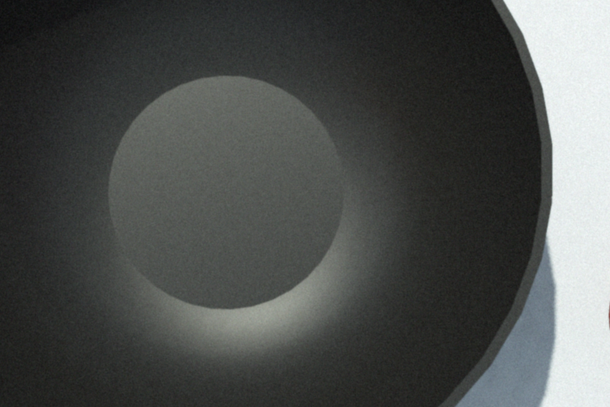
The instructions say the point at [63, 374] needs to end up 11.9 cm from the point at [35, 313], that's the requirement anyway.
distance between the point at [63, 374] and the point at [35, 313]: 2.1 cm
